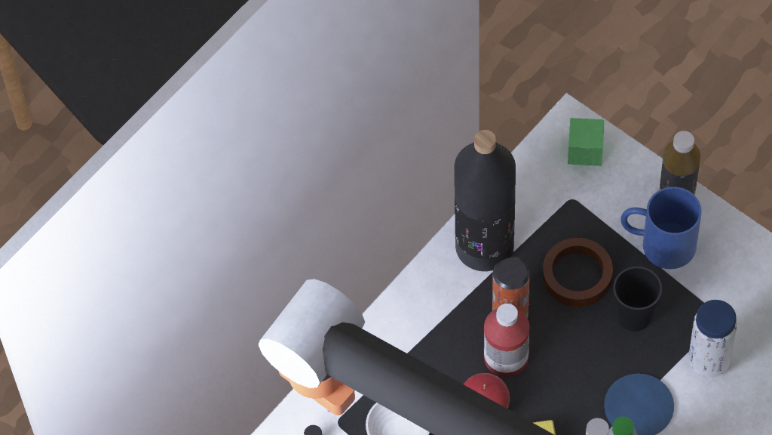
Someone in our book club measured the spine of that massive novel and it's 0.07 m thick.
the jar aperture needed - 0.06 m
